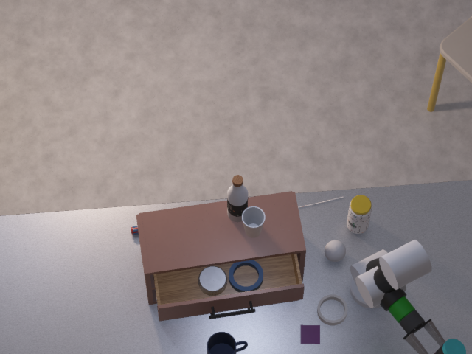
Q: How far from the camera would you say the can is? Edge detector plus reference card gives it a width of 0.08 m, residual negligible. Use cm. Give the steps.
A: Physical size = 8.0 cm (given)
Endpoints: (198, 280), (226, 280)
Apparent size = 226 − 198 = 28 px
Focal length ≈ 1620 px
Depth = focal length × physical size / apparent size = 1620 × 8.0 / 28 = 462.9 cm
